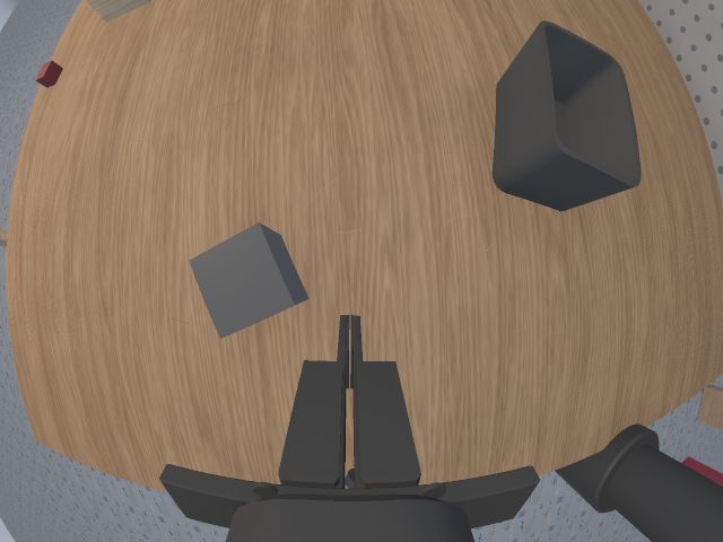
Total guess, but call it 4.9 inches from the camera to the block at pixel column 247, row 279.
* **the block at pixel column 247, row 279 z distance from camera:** 5.2 inches
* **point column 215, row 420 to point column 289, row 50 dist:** 10.4 inches
